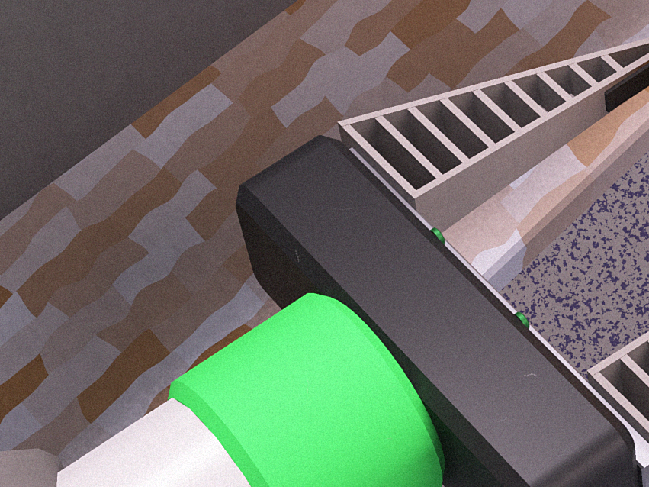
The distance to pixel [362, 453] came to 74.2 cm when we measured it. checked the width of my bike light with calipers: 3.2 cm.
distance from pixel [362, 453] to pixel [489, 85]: 15.5 cm.
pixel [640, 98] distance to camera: 96.8 cm.
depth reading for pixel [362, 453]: 74.2 cm.
